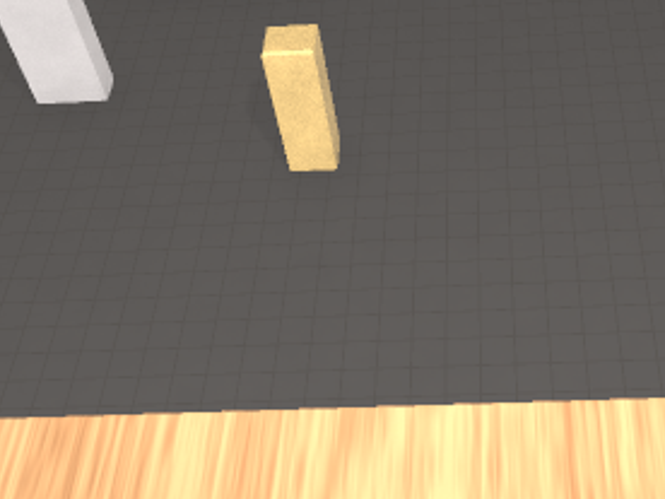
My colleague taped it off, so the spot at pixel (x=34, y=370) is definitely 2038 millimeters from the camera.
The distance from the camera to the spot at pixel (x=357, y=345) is 1960 millimeters.
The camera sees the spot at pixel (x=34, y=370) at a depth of 2038 millimeters.
